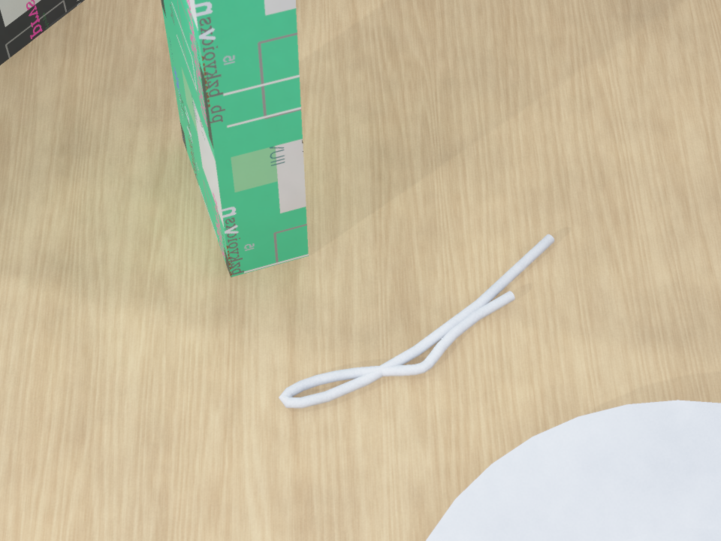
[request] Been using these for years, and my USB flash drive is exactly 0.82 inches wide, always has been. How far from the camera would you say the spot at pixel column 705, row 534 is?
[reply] Approximately 22.3 inches.
